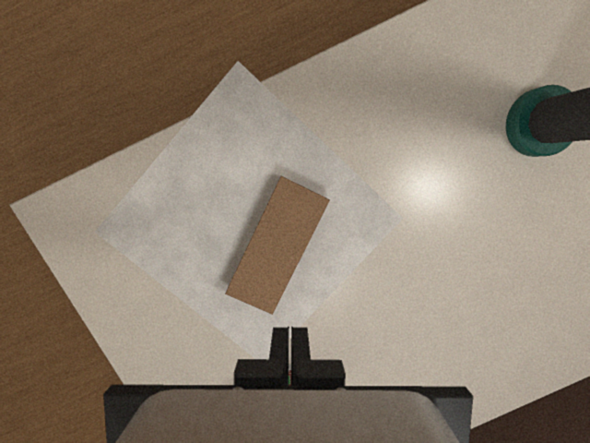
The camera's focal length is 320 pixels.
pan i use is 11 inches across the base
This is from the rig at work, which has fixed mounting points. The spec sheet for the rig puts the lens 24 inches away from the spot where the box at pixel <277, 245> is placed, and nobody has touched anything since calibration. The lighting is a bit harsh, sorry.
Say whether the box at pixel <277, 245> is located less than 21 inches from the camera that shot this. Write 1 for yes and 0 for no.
0
